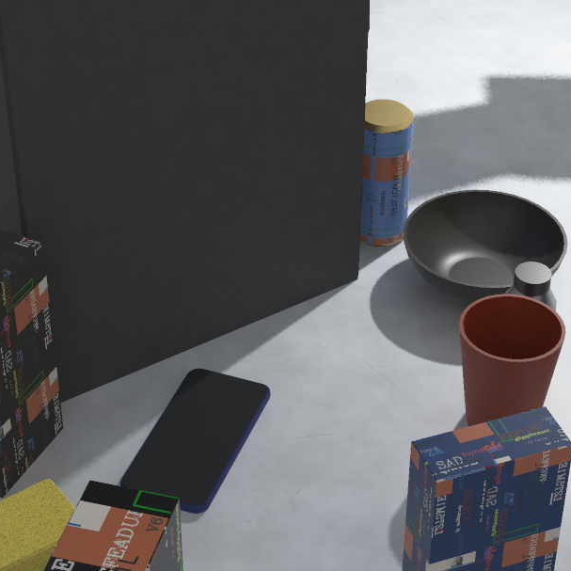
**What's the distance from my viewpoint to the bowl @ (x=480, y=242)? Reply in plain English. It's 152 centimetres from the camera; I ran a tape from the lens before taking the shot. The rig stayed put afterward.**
No need to estimate: it's 152 centimetres.

